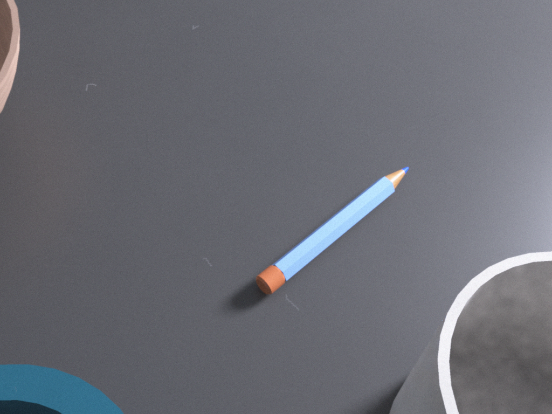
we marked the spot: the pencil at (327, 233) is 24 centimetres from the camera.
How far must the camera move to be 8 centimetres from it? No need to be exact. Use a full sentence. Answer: It works out to 16 centimetres.
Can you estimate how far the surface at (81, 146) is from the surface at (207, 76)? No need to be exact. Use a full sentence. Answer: Taking depth into account, the surface at (207, 76) and the surface at (81, 146) are 7 centimetres apart.
